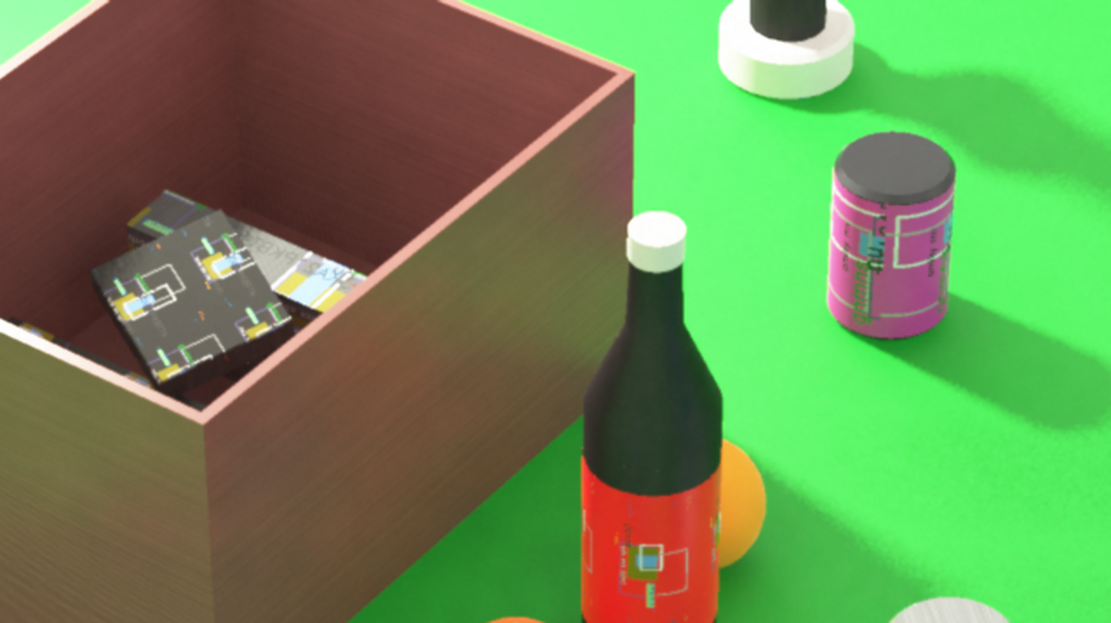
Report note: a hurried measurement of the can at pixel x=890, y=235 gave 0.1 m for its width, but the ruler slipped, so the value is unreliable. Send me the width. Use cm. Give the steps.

Distance from the camera ~ 295.0 cm
Edge pixels: (832, 232), (952, 238)
Span in the image = sqrt((952 - 832)**2 + (238 - 232)**2) = 120 px
Focal length ~ 4880 px
True span = distance from the camera * span in the image / focal length = 295.0 * 120 / 4880 = 7.3 cm
